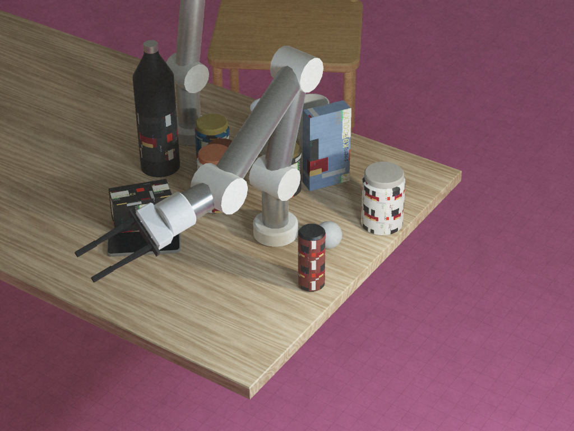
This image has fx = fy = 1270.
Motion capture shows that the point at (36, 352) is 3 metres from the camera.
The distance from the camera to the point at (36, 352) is 3 metres.
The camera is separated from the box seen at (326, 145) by 2.4 metres.
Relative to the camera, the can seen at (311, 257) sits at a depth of 2.2 metres.
